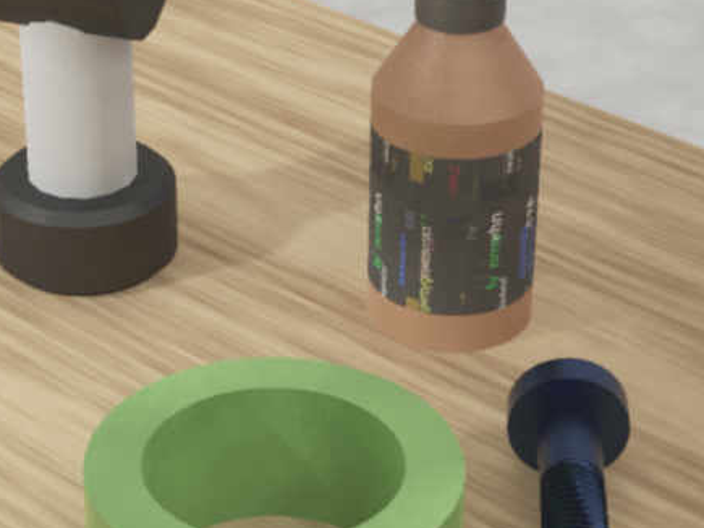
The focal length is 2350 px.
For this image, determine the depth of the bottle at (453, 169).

77.7 centimetres

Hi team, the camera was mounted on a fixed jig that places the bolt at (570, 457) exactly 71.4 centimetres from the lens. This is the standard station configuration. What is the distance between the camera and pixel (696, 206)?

90.4 centimetres

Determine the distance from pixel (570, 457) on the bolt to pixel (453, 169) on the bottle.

11.4 centimetres

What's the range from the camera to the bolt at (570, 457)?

71.4 centimetres

